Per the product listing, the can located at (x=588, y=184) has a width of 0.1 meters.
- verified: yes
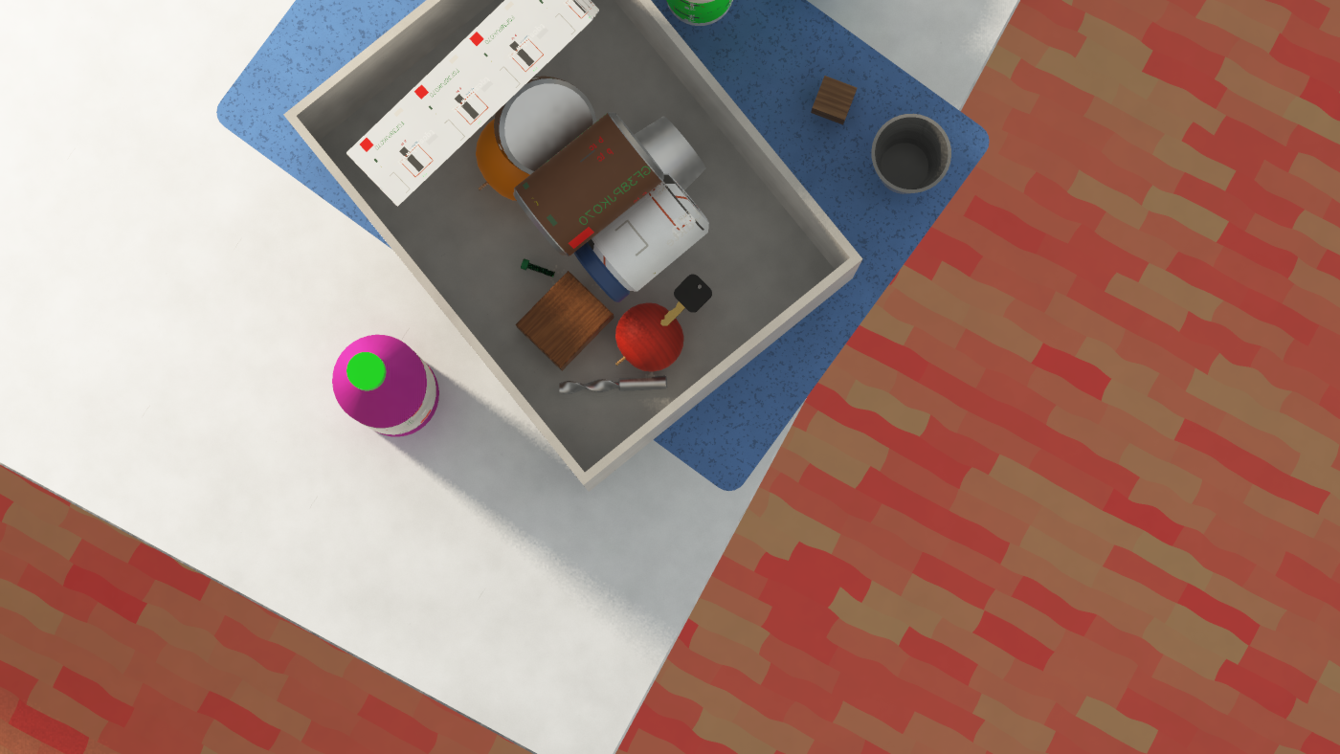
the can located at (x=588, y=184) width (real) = 0.1 meters.
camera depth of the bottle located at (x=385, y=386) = 3.79 meters.
